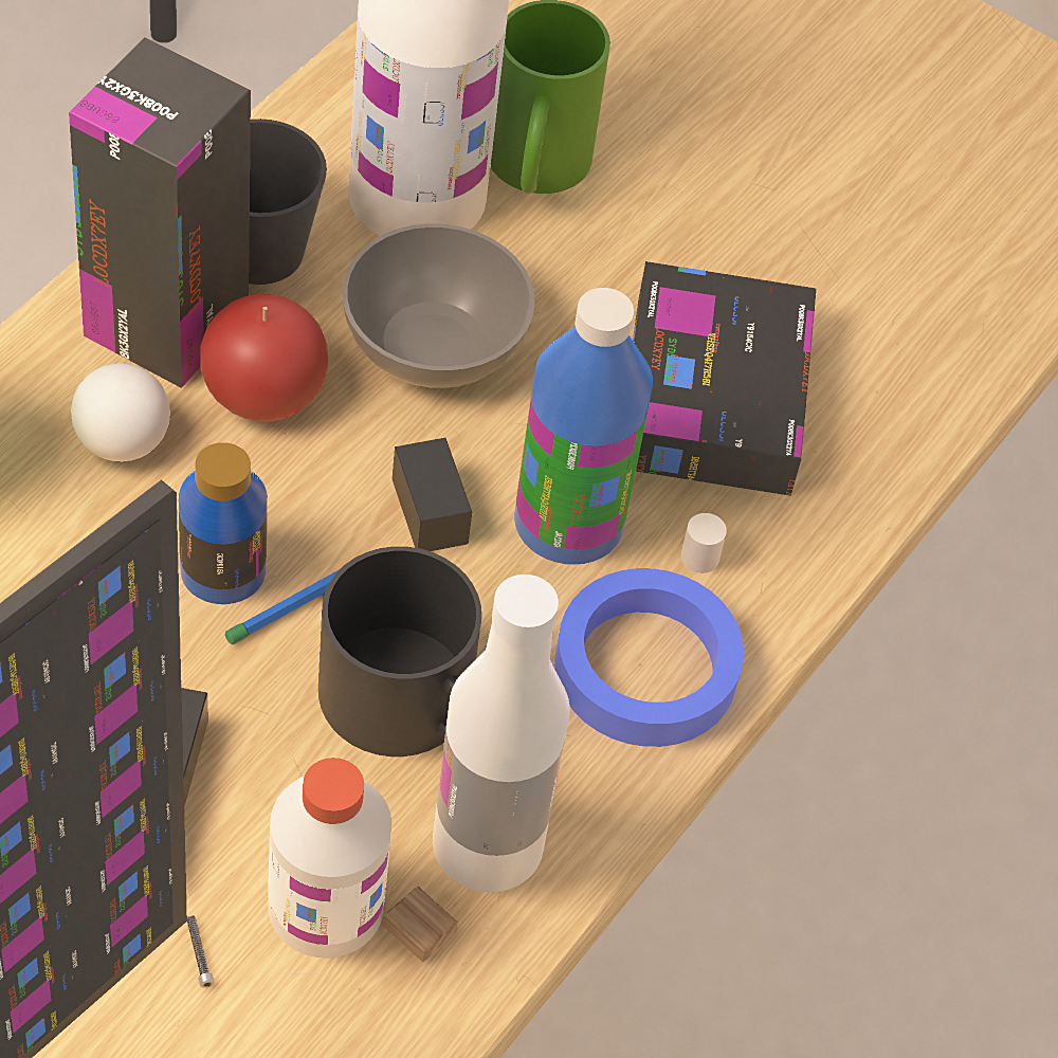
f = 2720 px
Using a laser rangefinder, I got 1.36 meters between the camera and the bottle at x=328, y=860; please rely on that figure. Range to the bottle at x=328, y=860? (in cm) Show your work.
Depth = 136.0 cm (given)
Answer: 136.0 cm
